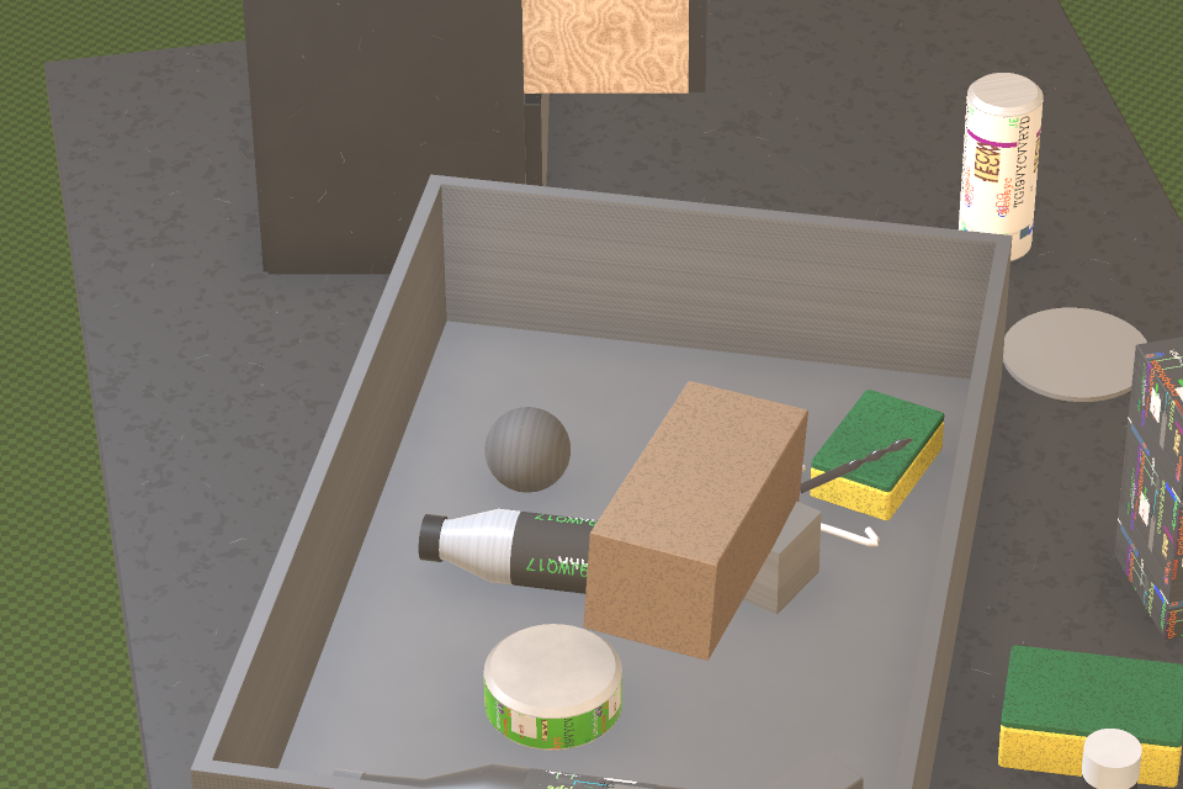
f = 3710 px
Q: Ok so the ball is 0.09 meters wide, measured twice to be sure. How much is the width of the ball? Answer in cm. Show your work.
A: Physical size ≈ 9.0 cm (from the question)
So the width is 9.0 cm.
